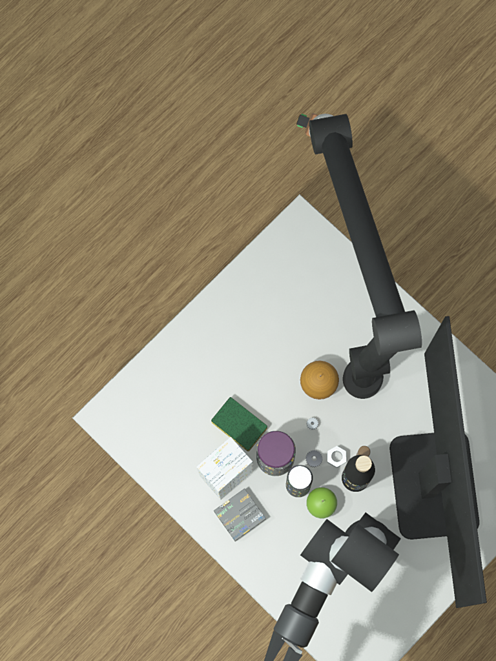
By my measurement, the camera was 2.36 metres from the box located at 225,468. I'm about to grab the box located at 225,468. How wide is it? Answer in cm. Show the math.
Depth = 236.0 cm, as given
Edges: (207, 484), (243, 452)
Apparent span = √((243 − 207)² + (484 − 452)²) = 48 px
Focal length ≈ 1310 px
Actual span = depth × apparent span ÷ focal length = 236.0 × 48 ÷ 1310 = 8.6 cm
